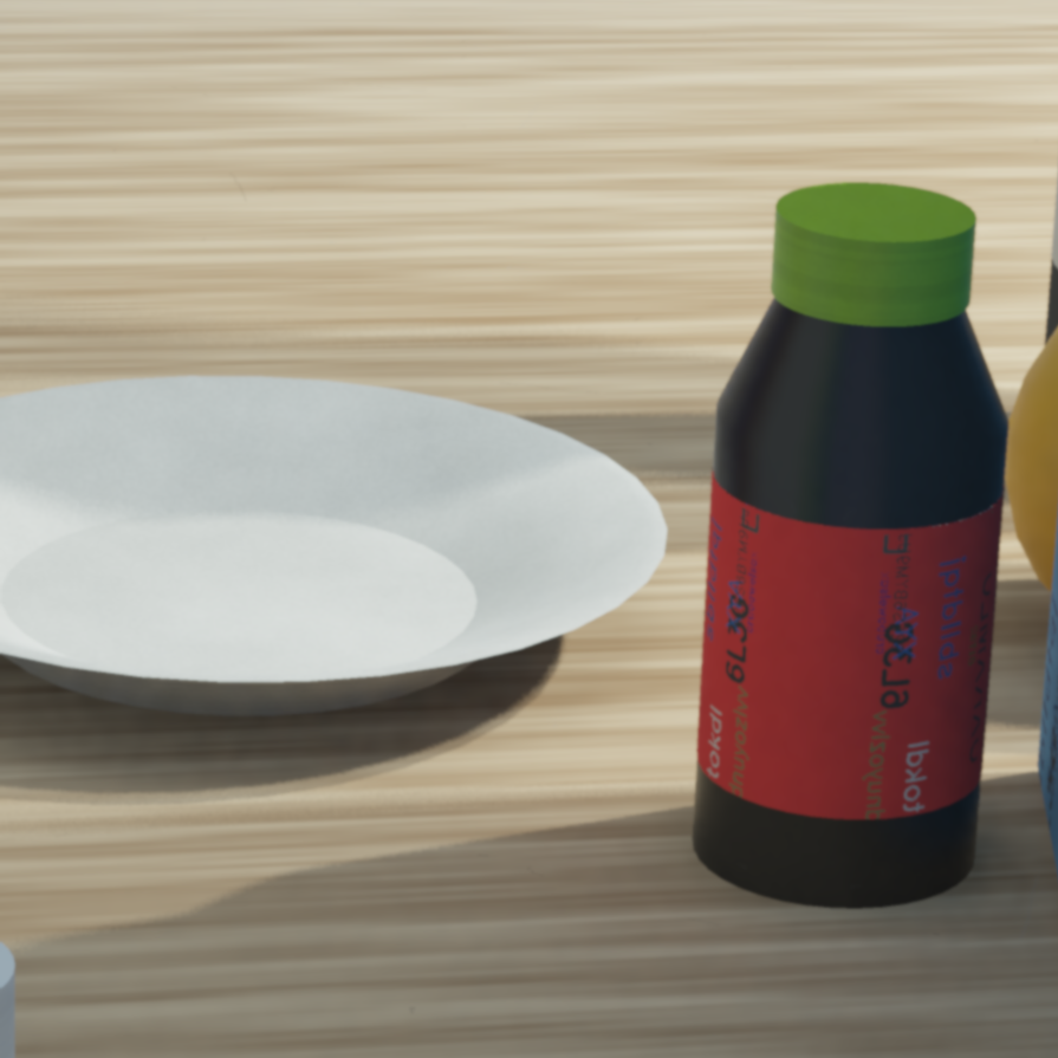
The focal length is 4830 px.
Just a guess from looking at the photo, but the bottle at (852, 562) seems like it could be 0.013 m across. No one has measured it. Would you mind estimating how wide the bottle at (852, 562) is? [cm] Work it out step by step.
Depth ≈ 72.9 cm
Edges: (708, 535), (999, 555)
Apparent size = √((999 − 708)² + (555 − 535)²) = 292 px
True size = depth × apparent size ÷ focal length = 72.9 × 292 ÷ 4830 = 4.4 cm
